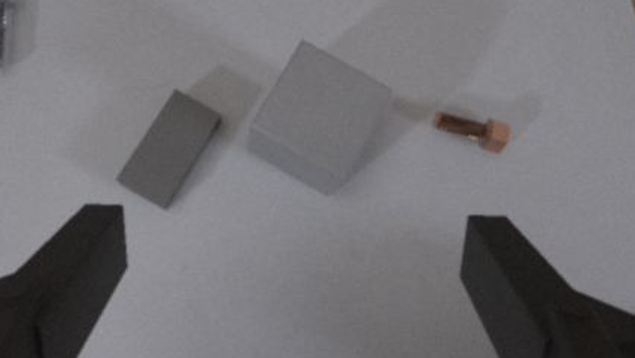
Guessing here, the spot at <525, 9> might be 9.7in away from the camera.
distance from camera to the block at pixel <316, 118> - 8.1in
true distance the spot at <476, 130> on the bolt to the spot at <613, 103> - 2.9in
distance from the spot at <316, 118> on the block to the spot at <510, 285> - 4.6in
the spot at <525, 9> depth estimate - 10.7in
